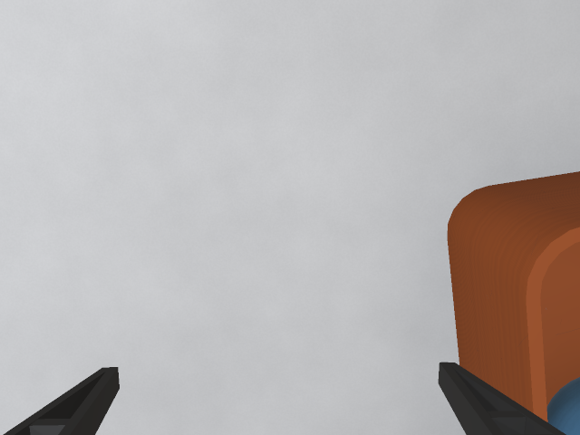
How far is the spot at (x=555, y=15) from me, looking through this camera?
About 7.9in
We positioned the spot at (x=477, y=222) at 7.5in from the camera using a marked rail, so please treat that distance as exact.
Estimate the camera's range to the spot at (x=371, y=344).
About 9.1in
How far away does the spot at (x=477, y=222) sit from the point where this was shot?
7.5in
